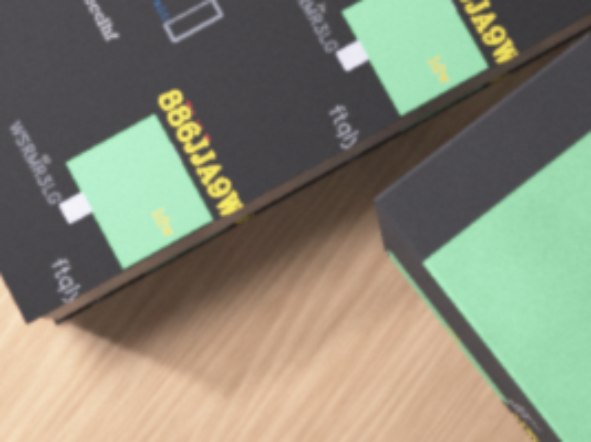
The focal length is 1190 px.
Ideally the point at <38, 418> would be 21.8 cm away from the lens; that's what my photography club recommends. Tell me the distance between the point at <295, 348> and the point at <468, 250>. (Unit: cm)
17.6 cm.
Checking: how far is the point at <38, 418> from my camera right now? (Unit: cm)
43.1 cm.
